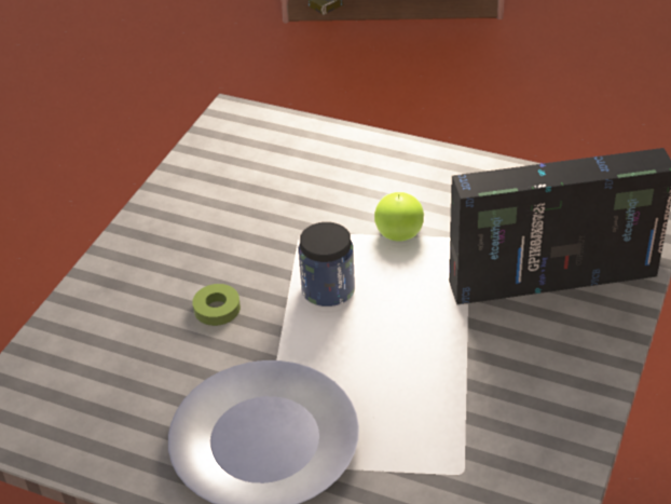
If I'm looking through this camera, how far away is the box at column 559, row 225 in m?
Its depth is about 1.68 m.
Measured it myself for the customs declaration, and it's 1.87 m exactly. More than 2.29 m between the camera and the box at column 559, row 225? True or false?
False
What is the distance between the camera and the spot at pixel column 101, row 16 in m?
Depth: 4.22 m.
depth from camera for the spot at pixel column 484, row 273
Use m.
It's 1.92 m away.
